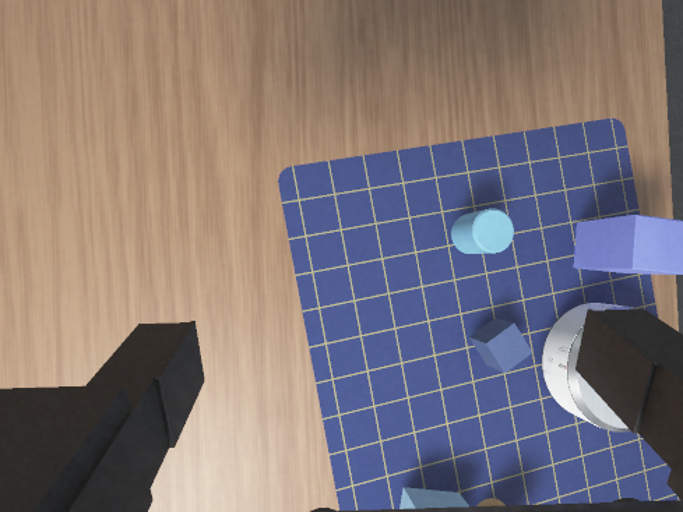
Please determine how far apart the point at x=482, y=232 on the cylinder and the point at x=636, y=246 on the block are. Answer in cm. 9 cm
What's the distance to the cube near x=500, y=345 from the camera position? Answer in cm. 28 cm
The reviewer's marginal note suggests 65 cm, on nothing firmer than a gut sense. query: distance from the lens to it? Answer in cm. 28 cm
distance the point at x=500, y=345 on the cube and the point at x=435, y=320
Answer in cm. 5 cm
